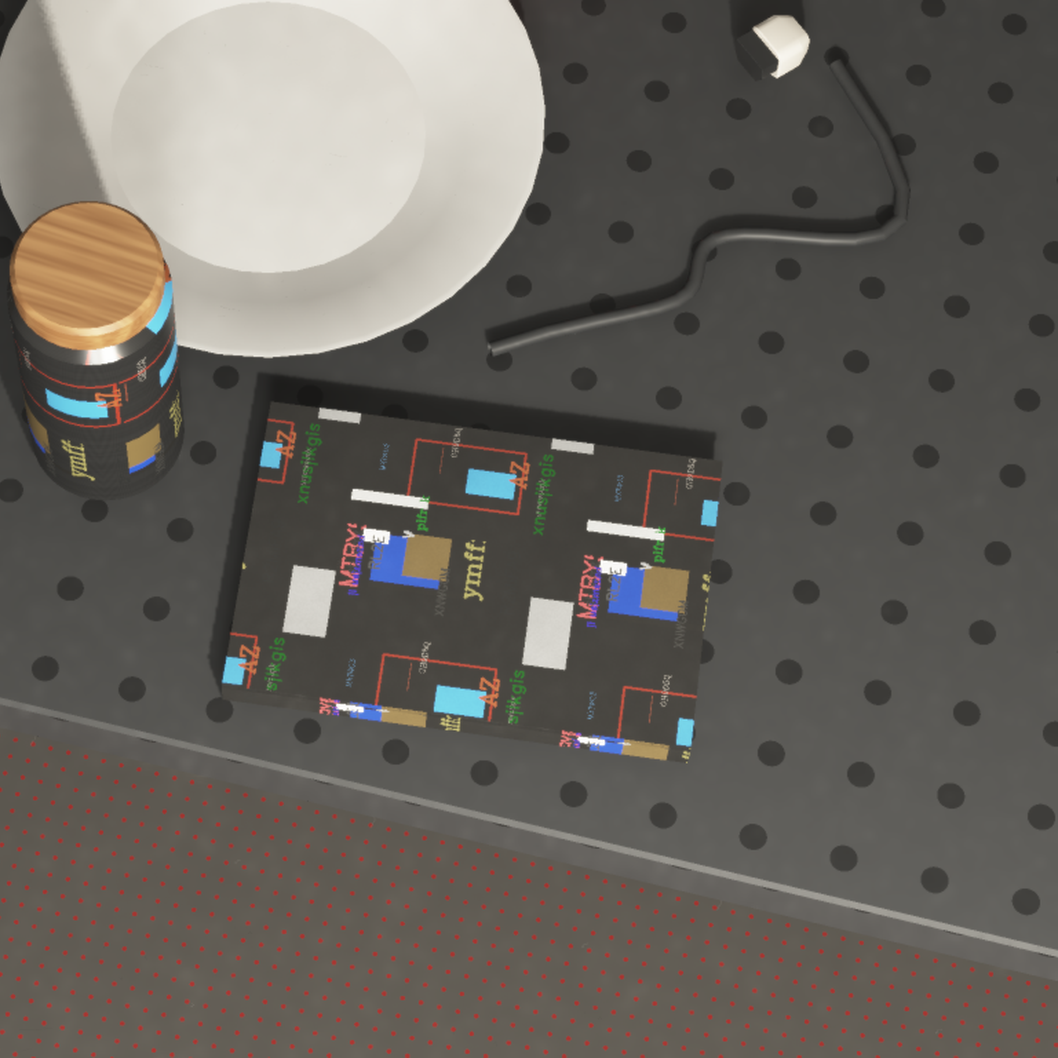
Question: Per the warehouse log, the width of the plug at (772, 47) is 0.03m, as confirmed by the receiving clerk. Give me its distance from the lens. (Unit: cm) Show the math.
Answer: Real size = 3.0 cm (as stated)
Edge pixels: (744, 65), (802, 30)
Size in pixels = sqrt((802 - 744)^2 + (65 - 30)^2) = 68 px
Focal length ≈ 3530 px
Depth = focal length * real size / size in pixels = 3530 * 3.0 / 68 = 155.7 cm
